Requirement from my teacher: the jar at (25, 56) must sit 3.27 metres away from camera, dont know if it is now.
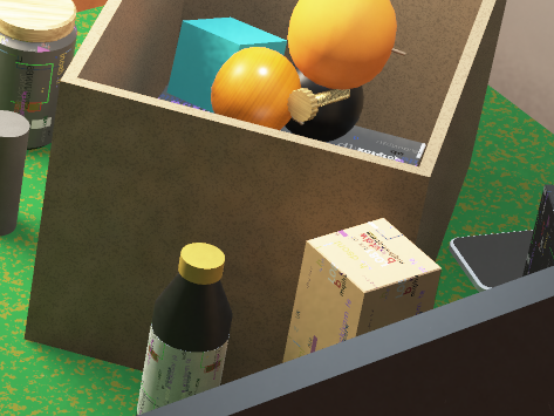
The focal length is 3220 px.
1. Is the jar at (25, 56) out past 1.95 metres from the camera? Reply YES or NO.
YES
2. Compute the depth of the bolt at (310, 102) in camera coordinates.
roughly 2.33 metres
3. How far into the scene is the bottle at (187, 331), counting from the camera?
roughly 2.17 metres
